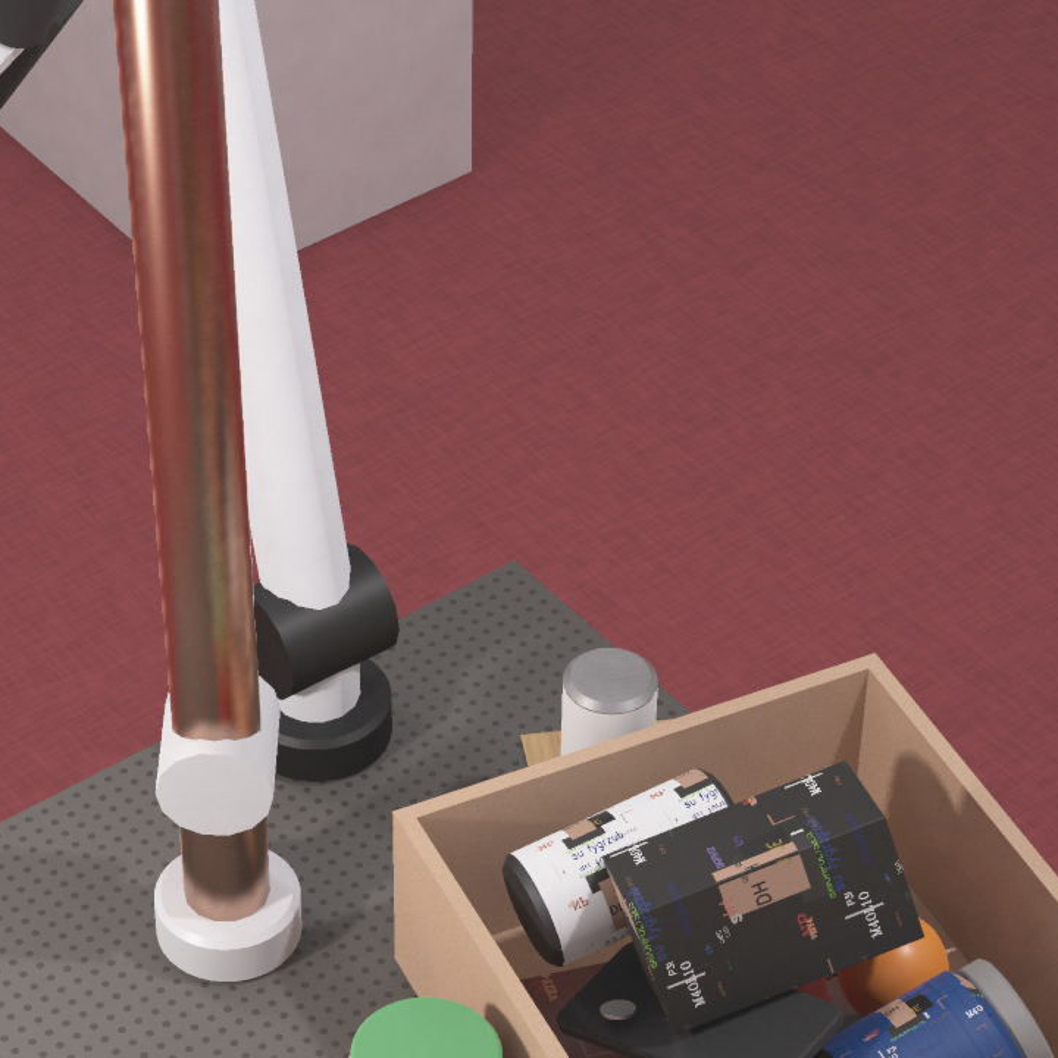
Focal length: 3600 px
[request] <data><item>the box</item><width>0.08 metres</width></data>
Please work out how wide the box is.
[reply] 0.08 metres.
